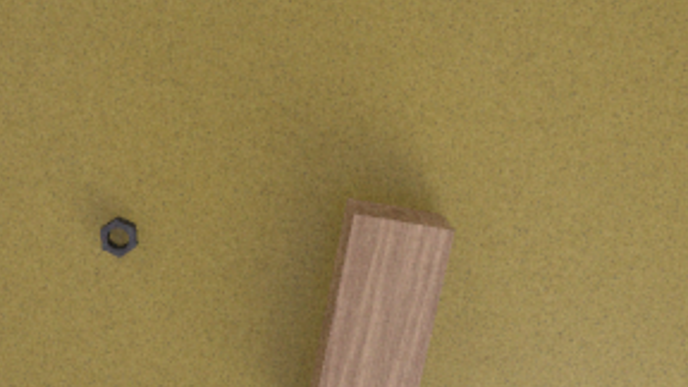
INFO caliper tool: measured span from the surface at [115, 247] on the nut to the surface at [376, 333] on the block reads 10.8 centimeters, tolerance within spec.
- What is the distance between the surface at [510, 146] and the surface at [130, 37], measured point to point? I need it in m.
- 0.154 metres
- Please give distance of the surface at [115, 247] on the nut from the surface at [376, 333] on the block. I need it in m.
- 0.108 metres
